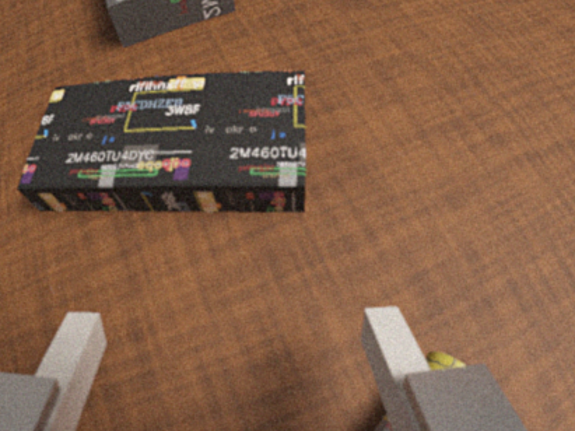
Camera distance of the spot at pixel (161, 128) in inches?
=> about 6.7 inches
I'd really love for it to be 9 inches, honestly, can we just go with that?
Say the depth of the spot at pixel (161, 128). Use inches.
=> about 6.7 inches
